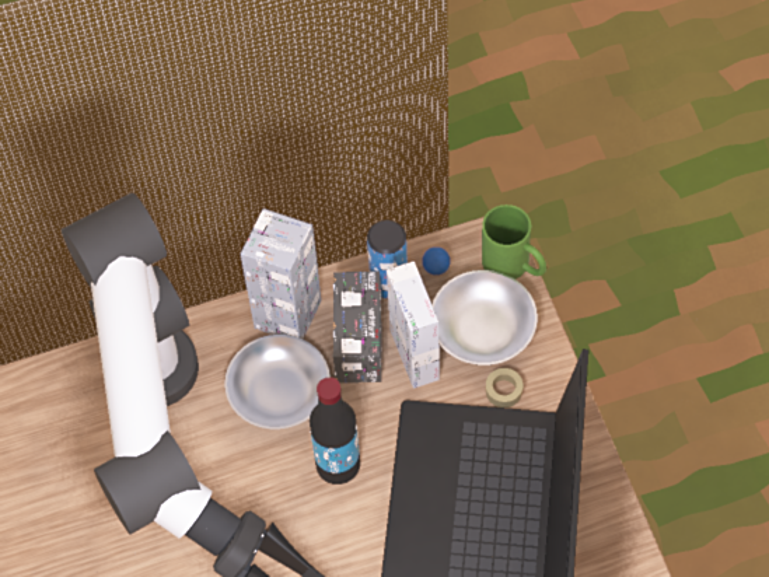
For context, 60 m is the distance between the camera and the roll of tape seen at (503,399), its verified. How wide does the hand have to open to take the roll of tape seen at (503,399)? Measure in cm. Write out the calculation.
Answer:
60 m can't be right, so I'll go by the picture.
Depth ~ 277.3 cm
Opposite edges: (486, 387), (521, 387)
Size in the image = 521 - 486 = 35 px
Focal length ~ 2050 px
True size = depth * size in the image / focal length = 277.3 * 35 / 2050 = 4.7 cm
